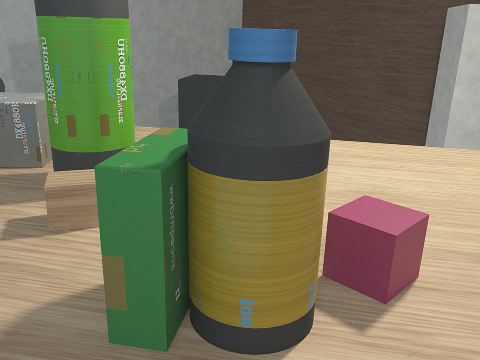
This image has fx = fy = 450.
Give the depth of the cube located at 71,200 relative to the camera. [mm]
325 millimeters or so.
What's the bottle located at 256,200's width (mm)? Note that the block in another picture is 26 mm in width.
Around 62 millimeters across.
